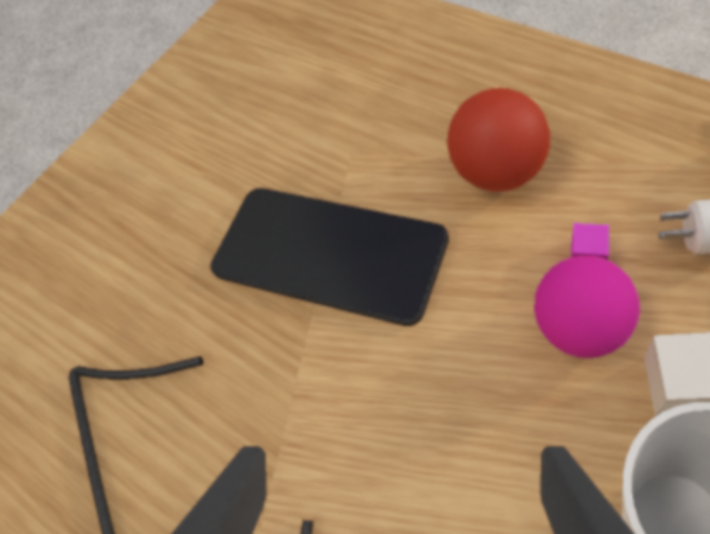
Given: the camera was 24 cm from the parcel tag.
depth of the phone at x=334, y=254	41.9 cm
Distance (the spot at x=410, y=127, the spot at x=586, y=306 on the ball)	21.1 cm
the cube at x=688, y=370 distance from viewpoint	30.8 cm
